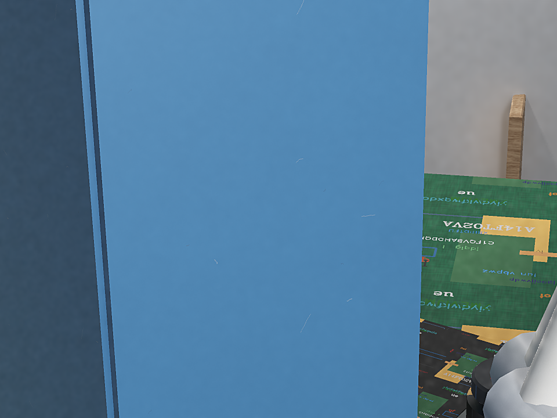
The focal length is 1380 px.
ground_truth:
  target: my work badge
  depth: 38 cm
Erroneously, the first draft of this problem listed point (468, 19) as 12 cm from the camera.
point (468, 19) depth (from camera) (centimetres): 348
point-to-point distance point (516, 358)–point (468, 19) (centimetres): 264
